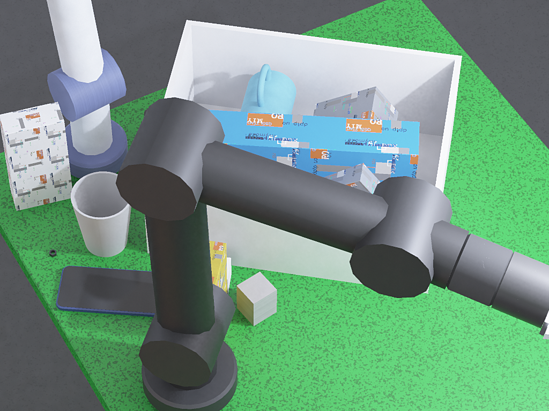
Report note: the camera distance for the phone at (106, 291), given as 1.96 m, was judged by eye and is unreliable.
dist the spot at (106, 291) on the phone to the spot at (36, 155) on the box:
0.22 m
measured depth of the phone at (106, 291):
2.58 m
